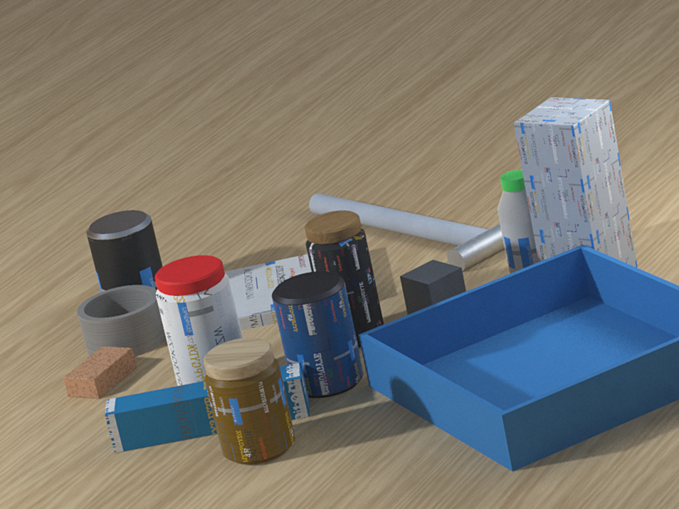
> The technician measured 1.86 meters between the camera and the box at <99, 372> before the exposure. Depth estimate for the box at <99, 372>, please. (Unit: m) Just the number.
1.86
